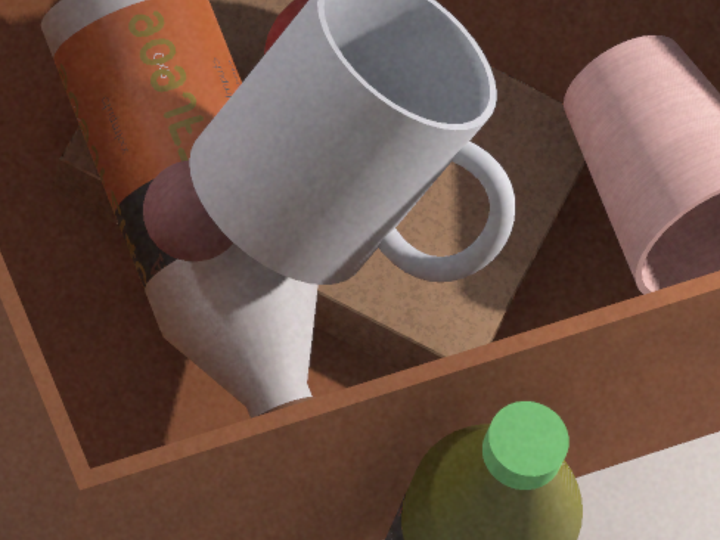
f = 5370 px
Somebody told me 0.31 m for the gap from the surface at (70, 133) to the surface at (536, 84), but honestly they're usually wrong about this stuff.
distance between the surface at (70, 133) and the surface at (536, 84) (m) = 0.2
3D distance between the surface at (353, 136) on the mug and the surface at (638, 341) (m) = 0.14
